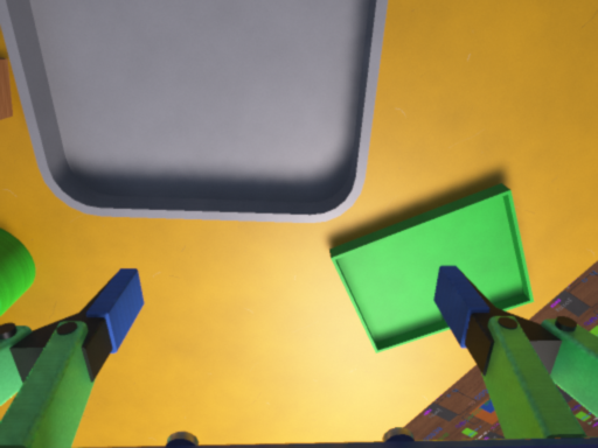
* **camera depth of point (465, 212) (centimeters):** 24.3
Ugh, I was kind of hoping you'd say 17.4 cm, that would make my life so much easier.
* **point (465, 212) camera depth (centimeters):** 24.3
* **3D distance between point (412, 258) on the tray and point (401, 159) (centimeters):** 6.8
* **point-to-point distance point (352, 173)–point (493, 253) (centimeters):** 11.4
